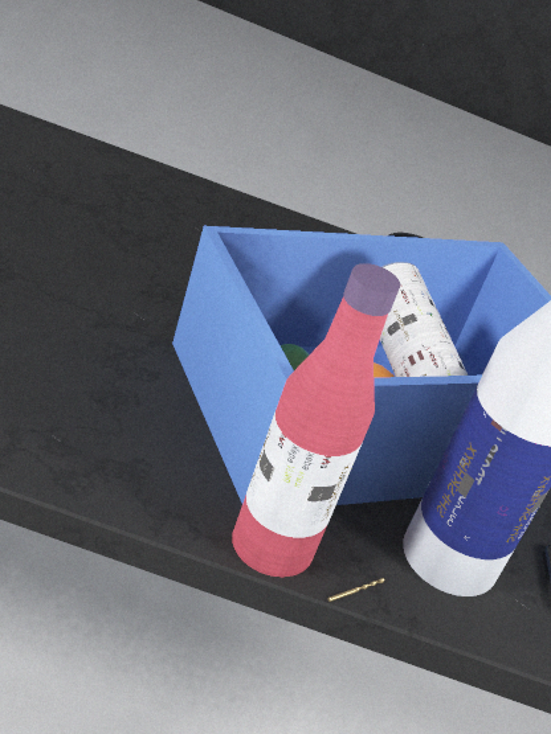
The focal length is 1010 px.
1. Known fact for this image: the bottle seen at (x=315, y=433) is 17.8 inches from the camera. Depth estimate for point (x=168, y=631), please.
~46.3 inches.
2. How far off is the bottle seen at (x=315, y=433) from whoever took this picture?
17.8 inches.
